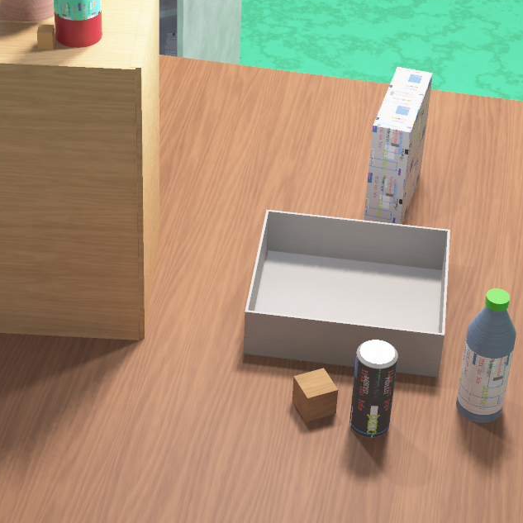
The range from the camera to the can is 1.96 m.
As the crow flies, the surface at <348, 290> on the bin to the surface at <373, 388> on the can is 0.31 m.
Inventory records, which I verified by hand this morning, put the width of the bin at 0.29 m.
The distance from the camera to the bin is 2.27 m.
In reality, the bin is 0.29 m wide.
